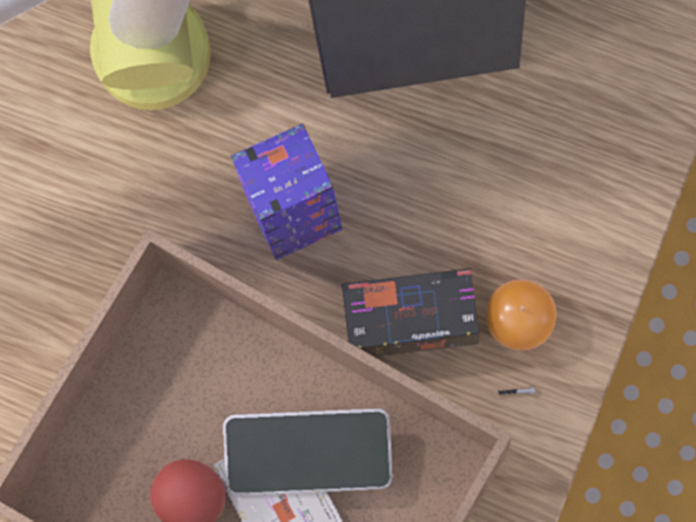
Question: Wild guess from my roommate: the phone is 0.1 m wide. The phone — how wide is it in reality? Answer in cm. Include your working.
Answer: Depth ~ 242.5 cm
Opposite edges: (306, 412), (309, 491)
Apparent span = sqrt((309 - 306)**2 + (491 - 412)**2) = 79 px
Focal length ~ 2500 px
Actual span = depth * apparent span / focal length = 242.5 * 79 / 2500 = 7.7 cm
